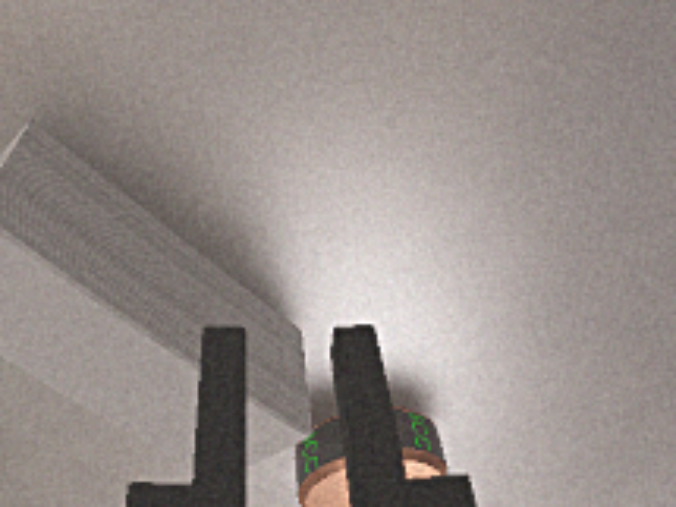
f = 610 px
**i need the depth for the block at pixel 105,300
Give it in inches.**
6.9 inches

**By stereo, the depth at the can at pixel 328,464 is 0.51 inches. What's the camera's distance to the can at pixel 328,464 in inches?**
0.51 inches can't be right. It looks like about 11.8 inches.

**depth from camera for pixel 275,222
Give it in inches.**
9.3 inches

